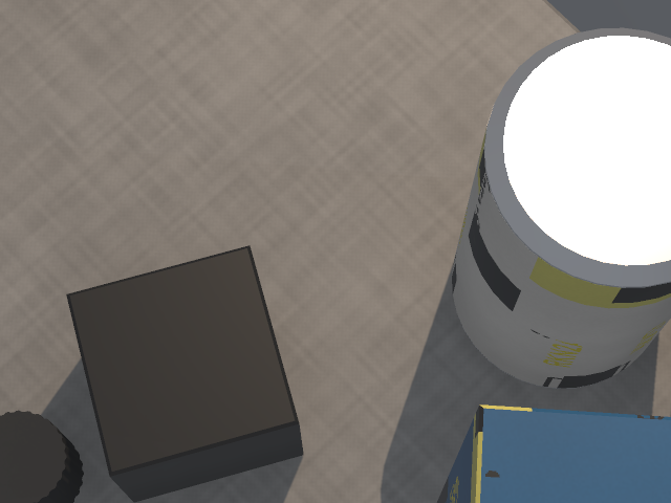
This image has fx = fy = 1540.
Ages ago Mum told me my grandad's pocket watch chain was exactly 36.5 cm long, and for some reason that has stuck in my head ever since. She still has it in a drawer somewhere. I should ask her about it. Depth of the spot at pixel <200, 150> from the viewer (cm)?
49.4

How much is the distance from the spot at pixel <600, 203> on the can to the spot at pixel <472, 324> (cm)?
10.5

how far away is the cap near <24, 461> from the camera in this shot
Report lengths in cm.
43.4

